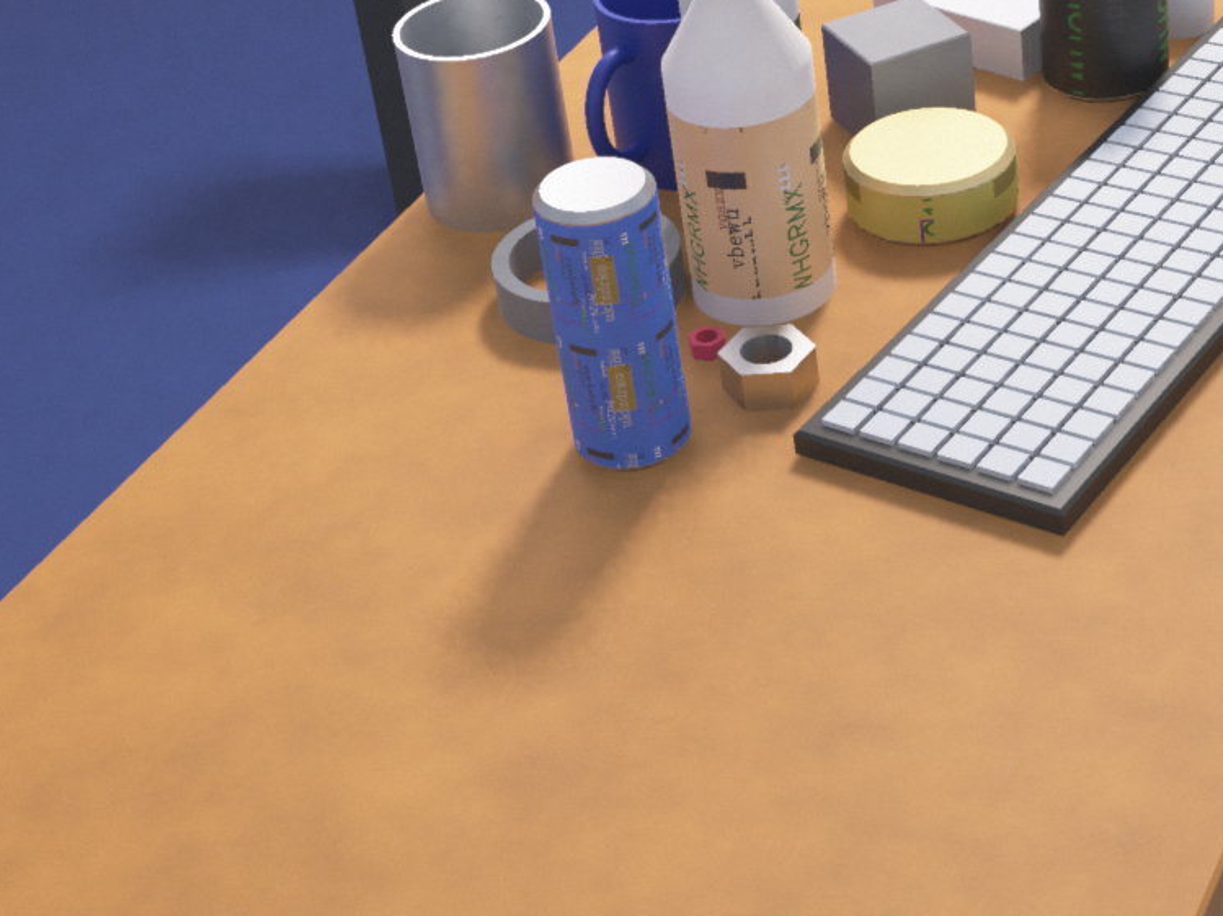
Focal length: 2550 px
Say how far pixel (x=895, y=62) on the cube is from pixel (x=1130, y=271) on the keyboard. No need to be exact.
19 cm
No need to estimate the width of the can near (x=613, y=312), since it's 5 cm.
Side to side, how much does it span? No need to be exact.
5 cm
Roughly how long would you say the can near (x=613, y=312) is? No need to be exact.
14 cm
